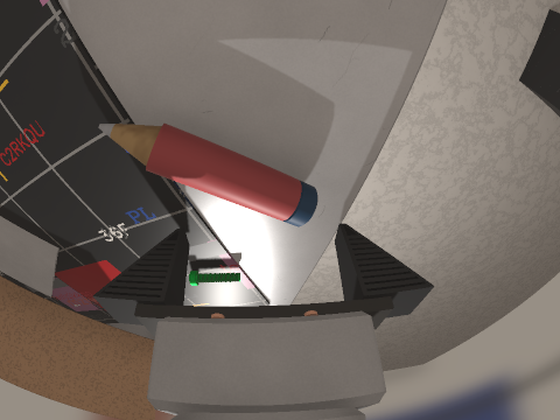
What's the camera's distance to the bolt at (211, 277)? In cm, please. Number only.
16.2
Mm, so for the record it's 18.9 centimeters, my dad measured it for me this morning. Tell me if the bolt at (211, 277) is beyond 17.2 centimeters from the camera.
yes
